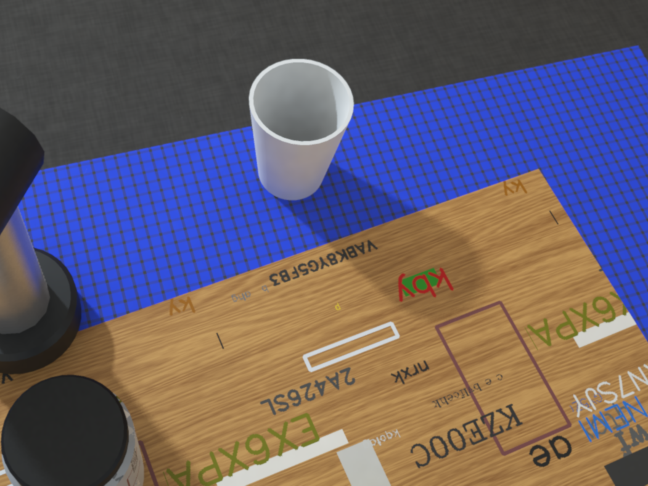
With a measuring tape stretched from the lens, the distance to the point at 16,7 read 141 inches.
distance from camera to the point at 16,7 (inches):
141
